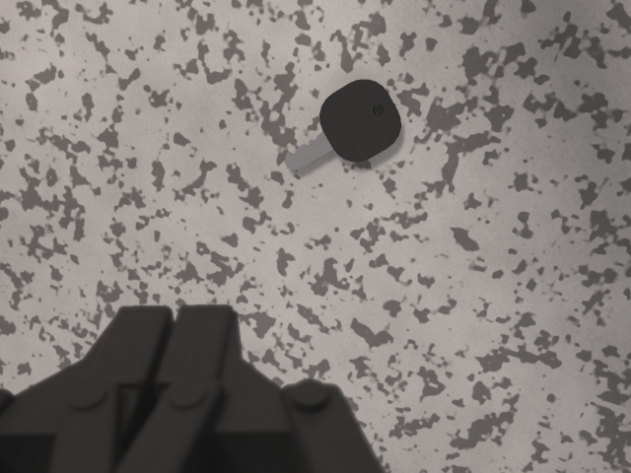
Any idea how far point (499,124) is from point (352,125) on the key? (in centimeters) 5.1 centimetres
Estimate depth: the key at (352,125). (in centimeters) 23.1 centimetres
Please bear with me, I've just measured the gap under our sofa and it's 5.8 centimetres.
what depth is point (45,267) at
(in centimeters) 28.1 centimetres
